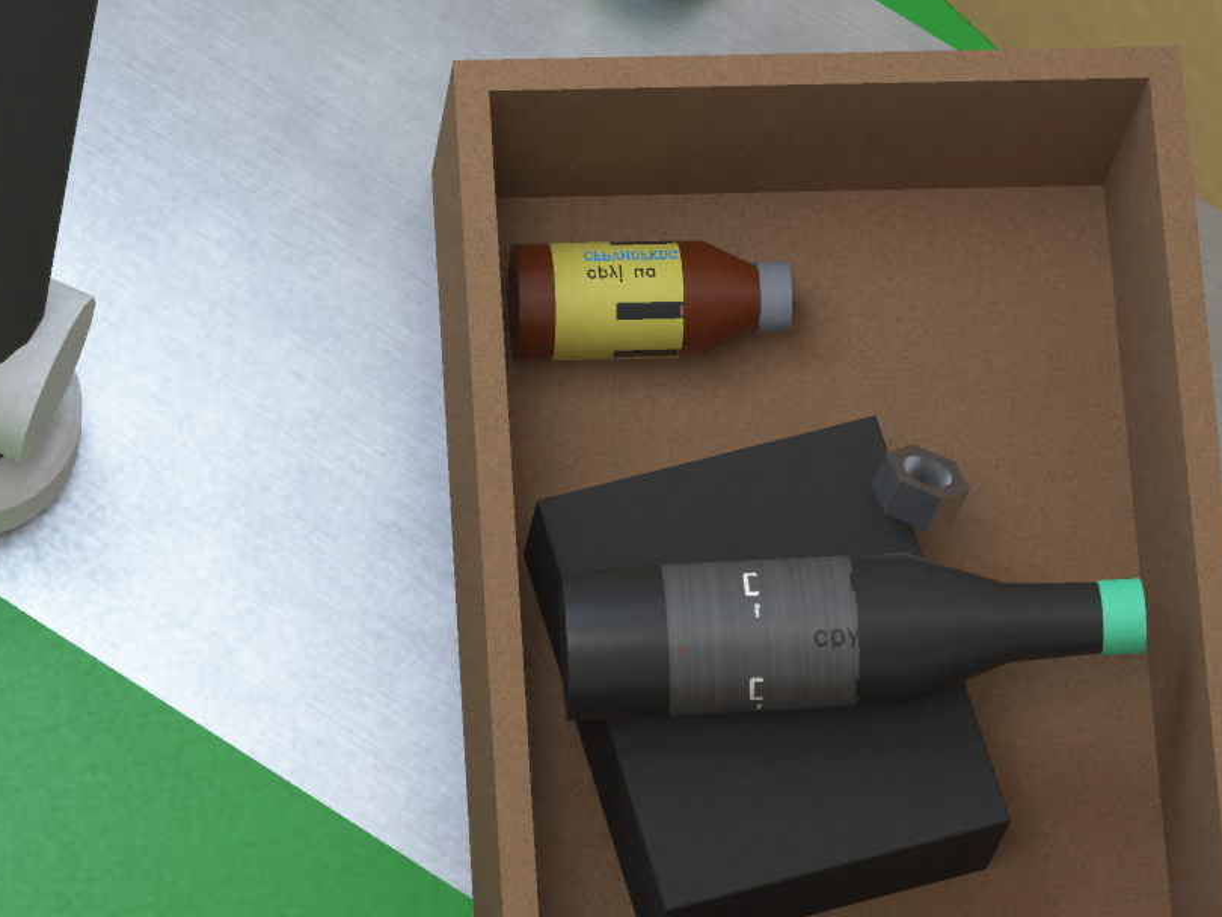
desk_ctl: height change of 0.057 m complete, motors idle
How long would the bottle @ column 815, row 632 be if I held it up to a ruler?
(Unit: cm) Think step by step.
Depth ≈ 282.8 cm
Edges: (560, 645), (1146, 615)
Apparent size = sqrt((1146 - 560)^2 + (645 - 615)^2) = 587 px
Focal length ≈ 7140 px
Real size = depth * apparent size / focal length = 282.8 * 587 / 7140 = 23.2 cm
